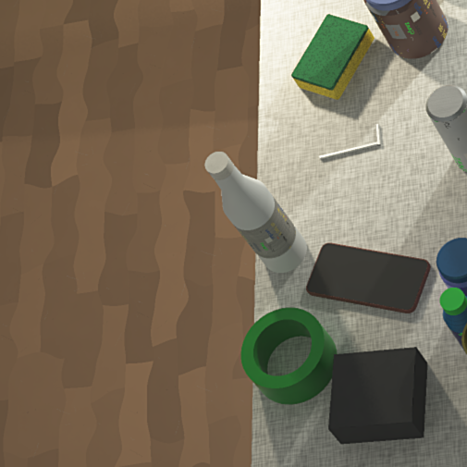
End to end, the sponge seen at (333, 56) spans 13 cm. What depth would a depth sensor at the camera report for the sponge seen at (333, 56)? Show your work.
Actual size ≈ 13.0 cm (from the question)
Edge pixels: (312, 91), (353, 21)
Size in the image = √((353 − 312)² + (91 − 21)²) = 81 px
Focal length ≈ 2220 px
Depth = focal length × actual size ÷ size in the image = 2220 × 13.0 ÷ 81 = 356.3 cm
